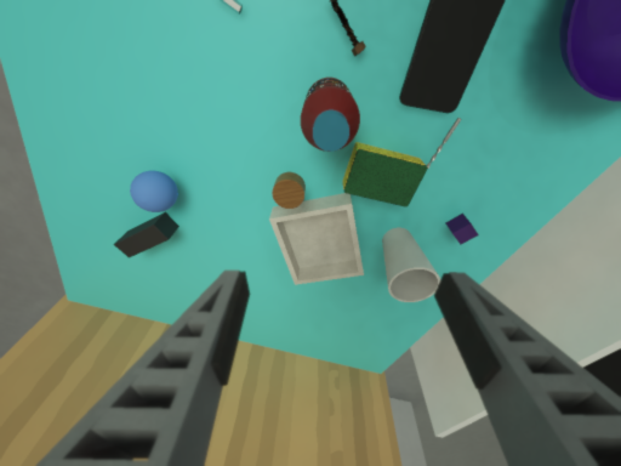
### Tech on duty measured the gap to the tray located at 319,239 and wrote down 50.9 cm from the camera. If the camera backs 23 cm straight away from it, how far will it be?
73.9 cm

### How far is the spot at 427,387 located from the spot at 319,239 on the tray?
66.7 cm

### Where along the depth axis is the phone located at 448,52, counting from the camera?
32.4 cm

